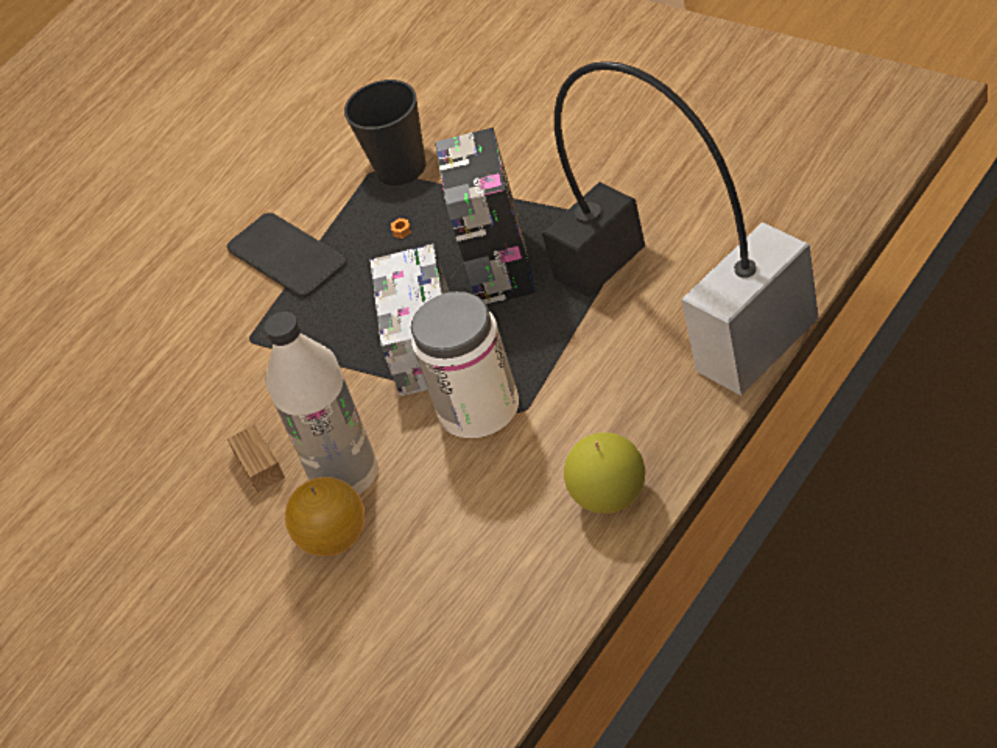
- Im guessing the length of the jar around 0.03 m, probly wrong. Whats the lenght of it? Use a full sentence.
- Along its longest axis, the jar measures 0.14 m.
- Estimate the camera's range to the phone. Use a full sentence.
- The phone has a depth from the camera of 2.08 m.
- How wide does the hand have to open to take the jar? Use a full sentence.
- The physical width of the jar comes out to 0.08 m.
